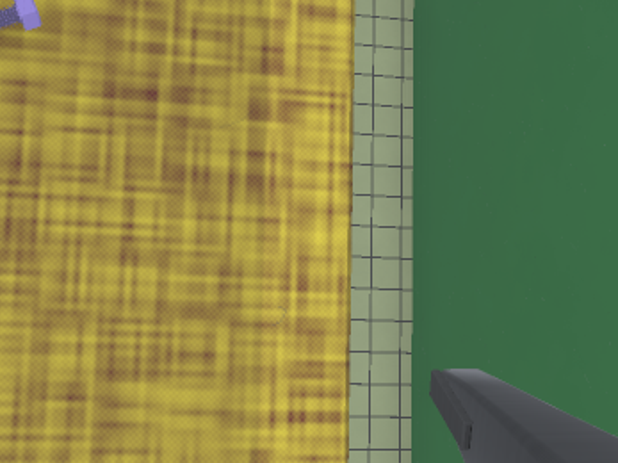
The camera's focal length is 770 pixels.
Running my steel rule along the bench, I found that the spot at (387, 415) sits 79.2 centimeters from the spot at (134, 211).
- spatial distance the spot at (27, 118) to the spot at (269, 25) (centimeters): 7.7
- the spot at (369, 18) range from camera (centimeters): 99.4
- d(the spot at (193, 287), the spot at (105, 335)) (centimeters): 2.8
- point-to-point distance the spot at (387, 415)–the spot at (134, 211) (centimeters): 79.2
